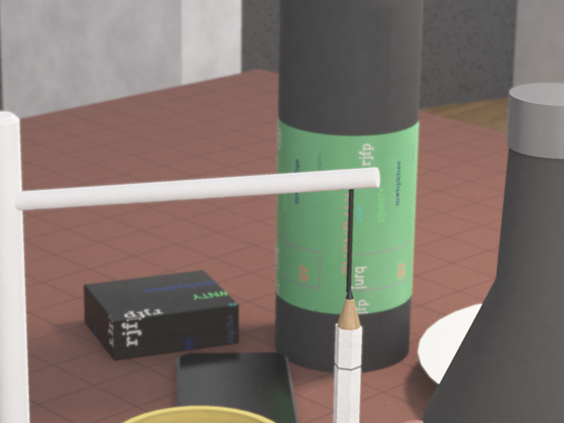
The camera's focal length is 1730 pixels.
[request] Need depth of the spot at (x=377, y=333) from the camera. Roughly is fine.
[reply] 1.09 metres
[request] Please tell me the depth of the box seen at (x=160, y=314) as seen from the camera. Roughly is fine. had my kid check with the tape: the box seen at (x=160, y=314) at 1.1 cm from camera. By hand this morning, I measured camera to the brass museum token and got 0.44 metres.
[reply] 1.1 cm can't be right. It looks like about 1.11 metres.
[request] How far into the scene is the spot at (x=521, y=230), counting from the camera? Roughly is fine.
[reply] 0.55 metres
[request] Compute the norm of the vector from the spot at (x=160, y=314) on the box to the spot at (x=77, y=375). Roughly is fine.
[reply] 0.07 metres
